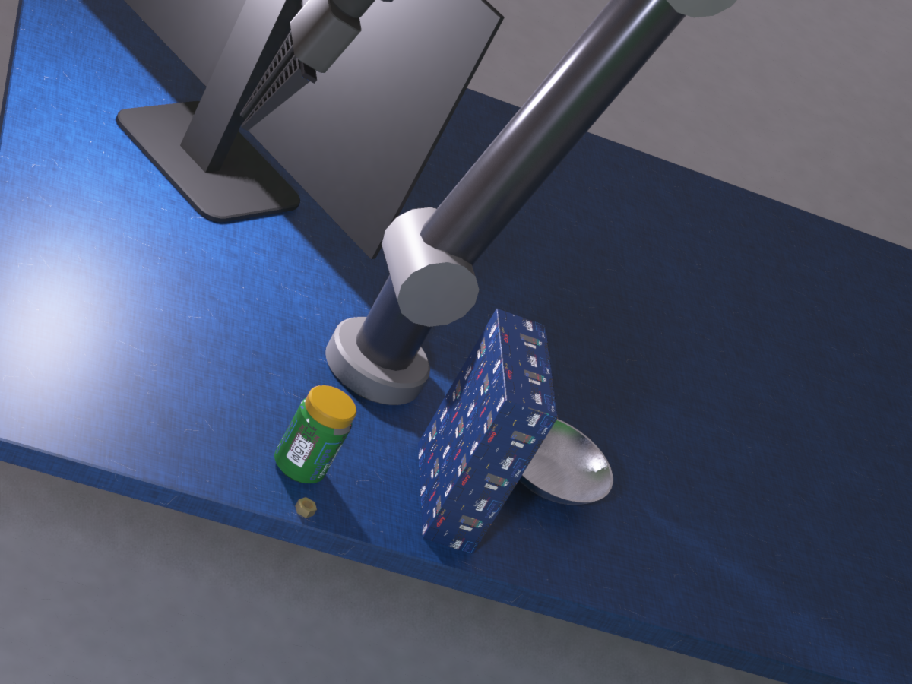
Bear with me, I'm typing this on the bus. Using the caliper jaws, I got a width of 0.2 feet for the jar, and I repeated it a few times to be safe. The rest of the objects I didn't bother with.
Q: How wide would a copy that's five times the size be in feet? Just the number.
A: 1
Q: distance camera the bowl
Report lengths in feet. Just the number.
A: 8.8
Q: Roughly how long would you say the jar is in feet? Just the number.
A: 0.4
